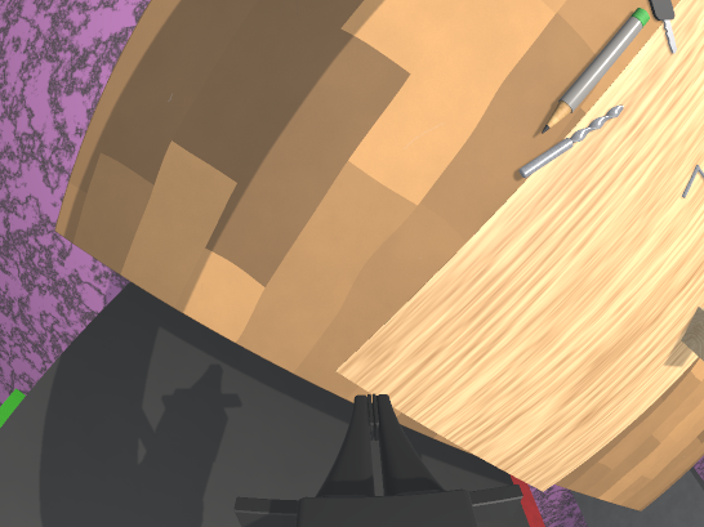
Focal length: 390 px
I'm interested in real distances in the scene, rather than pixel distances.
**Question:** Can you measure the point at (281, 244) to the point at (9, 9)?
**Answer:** Around 1.364 m

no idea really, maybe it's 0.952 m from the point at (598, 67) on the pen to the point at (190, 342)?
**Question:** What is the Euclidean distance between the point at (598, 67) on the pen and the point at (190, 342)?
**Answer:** Around 0.557 m

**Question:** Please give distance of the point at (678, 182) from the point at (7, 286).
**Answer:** Around 1.73 m

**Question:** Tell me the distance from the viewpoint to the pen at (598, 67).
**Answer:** Around 0.172 m

